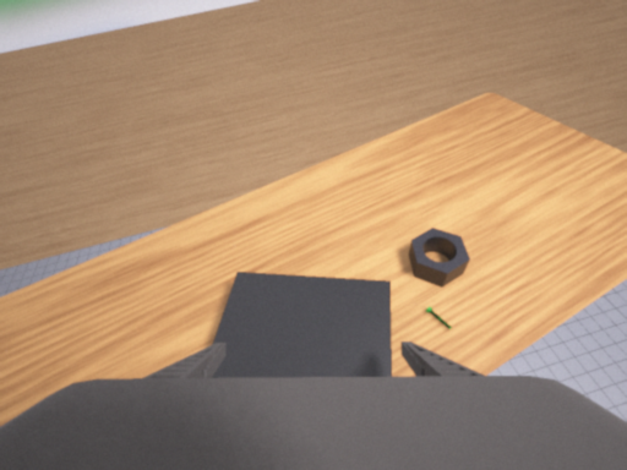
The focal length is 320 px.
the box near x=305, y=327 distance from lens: 207 millimetres
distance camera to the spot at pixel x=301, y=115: 1947 millimetres
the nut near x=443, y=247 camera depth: 257 millimetres
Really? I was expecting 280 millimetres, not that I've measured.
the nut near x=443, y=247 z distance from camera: 257 millimetres
